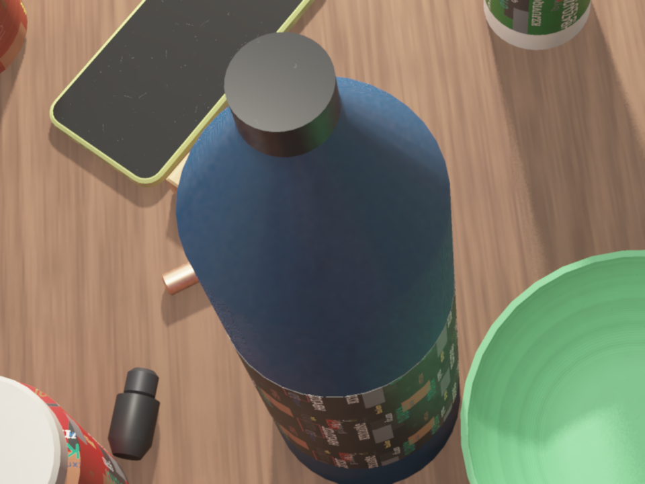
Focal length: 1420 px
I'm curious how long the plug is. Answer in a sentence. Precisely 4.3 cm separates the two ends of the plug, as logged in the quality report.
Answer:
The true length of the plug, not its pixel size, is 4.3 cm.
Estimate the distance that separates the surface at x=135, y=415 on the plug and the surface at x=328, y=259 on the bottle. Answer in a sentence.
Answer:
In the real scene, the surface at x=135, y=415 on the plug and the surface at x=328, y=259 on the bottle are separated by 26.4 cm, point to point.
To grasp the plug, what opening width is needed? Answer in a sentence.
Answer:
The plug has a width of 2 cm.
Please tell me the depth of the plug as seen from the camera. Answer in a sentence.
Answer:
In camera coordinates, the plug has a depth of 65.7 cm.
